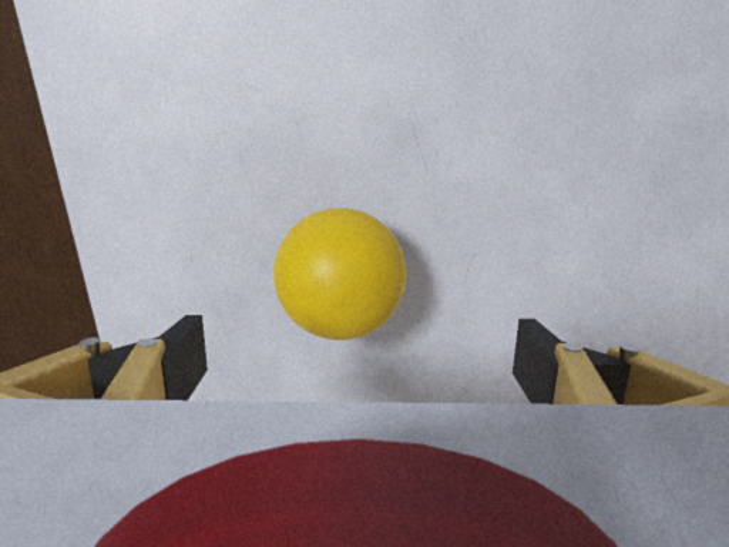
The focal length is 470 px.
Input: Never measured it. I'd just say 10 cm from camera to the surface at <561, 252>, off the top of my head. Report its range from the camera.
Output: about 26.8 cm
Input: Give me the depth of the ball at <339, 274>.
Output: about 20.2 cm
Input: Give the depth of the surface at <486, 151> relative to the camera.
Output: about 24.9 cm
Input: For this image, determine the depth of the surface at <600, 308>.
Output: about 27.9 cm
